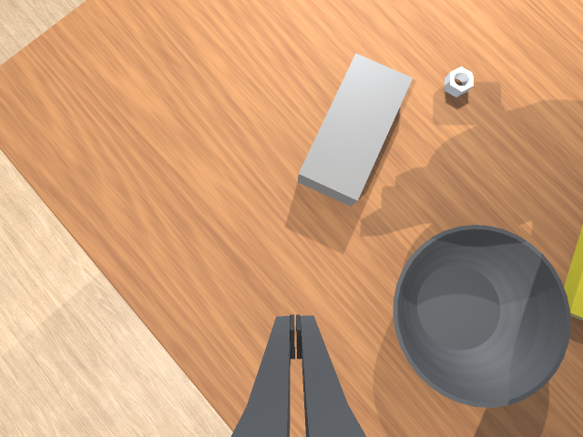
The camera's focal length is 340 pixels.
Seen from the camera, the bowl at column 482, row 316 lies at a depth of 26.2 cm.
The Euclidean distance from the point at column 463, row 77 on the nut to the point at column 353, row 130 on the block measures 11.6 cm.
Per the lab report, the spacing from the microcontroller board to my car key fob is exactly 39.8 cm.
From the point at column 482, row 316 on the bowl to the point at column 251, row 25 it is 30.9 cm.
